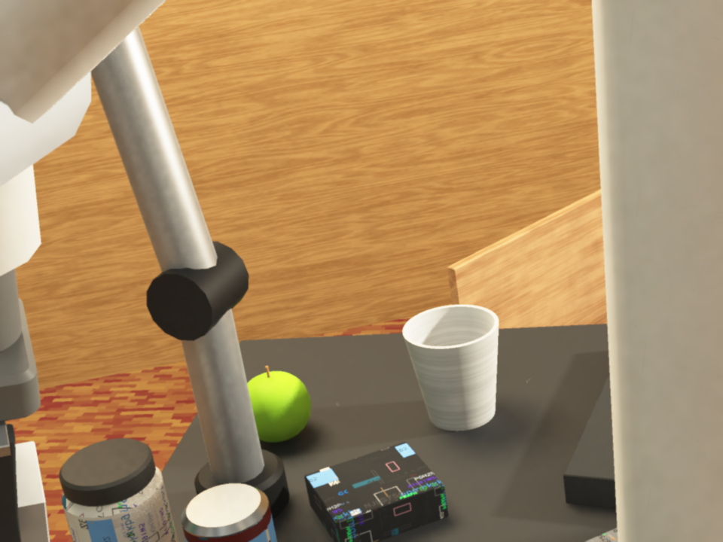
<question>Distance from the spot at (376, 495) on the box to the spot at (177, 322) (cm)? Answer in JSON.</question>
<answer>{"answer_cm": 19.4}</answer>
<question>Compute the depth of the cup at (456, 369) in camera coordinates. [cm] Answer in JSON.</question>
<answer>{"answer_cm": 101.4}</answer>
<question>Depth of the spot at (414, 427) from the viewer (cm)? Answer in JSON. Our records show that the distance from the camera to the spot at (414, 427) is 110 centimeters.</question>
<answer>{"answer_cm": 110}</answer>
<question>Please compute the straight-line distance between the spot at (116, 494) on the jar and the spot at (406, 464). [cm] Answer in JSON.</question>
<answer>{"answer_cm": 27.4}</answer>
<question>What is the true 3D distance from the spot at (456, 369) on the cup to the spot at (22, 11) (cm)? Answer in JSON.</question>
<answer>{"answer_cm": 64}</answer>
